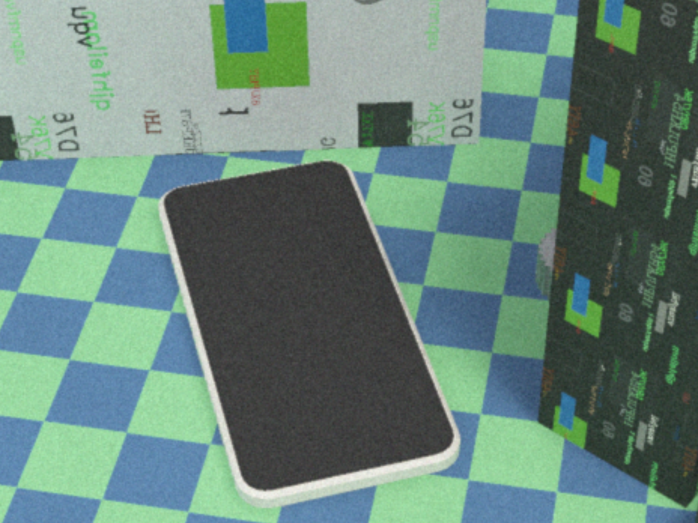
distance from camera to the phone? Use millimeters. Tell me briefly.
Maybe 606 millimeters.
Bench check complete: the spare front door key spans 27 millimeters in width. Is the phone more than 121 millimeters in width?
no
